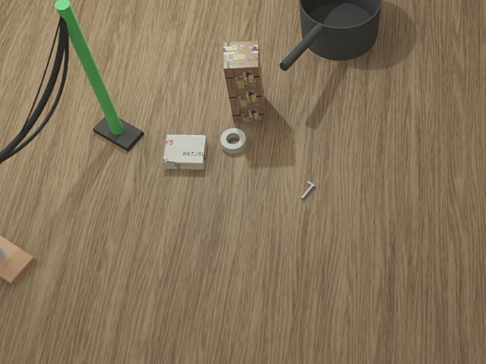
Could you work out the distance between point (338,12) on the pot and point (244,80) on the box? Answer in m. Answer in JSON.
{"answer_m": 0.43}
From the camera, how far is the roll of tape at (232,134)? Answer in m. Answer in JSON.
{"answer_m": 1.64}
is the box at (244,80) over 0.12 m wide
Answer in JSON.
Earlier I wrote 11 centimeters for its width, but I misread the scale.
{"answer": false}
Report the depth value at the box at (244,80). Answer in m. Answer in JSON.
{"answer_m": 1.53}
